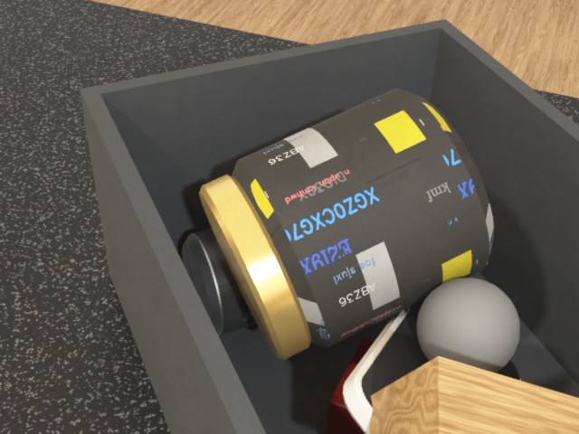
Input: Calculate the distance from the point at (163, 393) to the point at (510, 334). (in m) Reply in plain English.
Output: Between the point at (163, 393) and the point at (510, 334), the distance is 0.158 m.
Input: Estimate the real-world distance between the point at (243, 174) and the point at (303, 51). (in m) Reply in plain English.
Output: In the real scene, the point at (243, 174) and the point at (303, 51) are separated by 0.12 m, point to point.
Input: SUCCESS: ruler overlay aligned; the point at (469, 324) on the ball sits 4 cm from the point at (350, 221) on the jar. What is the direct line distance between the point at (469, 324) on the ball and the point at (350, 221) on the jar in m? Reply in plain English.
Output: The 3D distance between the point at (469, 324) on the ball and the point at (350, 221) on the jar comes to 0.04 m.
